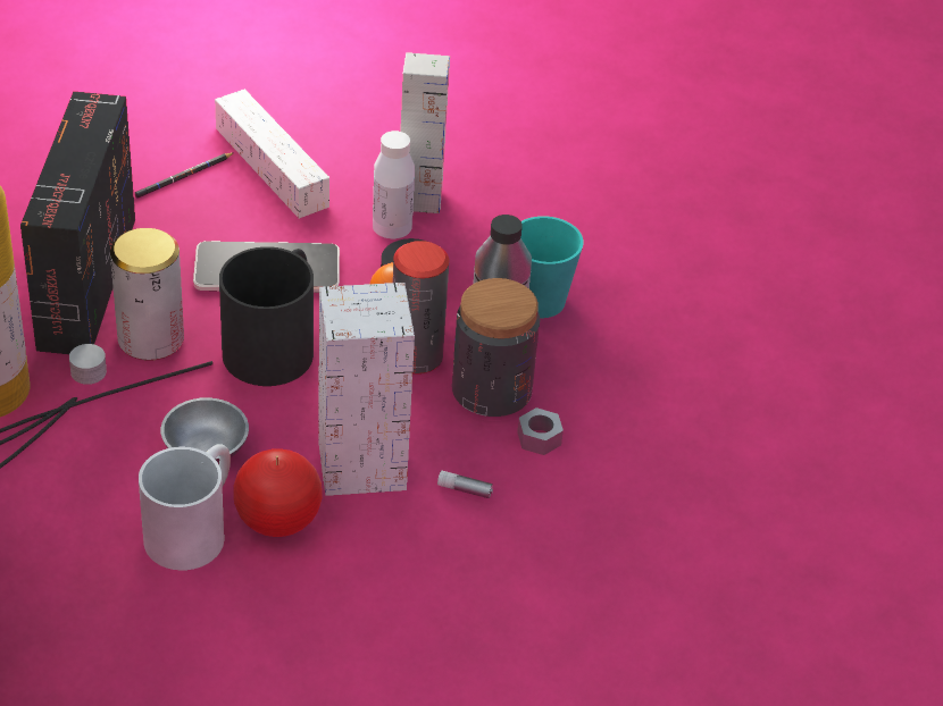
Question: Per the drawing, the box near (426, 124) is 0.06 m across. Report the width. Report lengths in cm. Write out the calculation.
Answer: Actual size = 6.0 cm (given)
No estimate is needed, so the answer is 6.0 cm.
